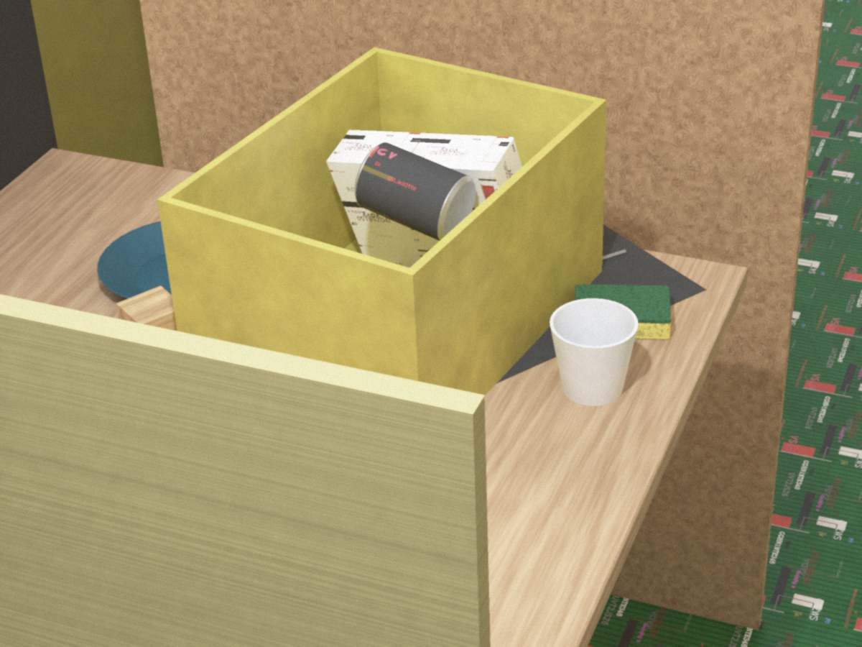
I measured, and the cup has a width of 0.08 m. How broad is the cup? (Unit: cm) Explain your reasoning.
True span = 8.0 cm (your figure)
There's nothing to calculate: the width is 8.0 cm.
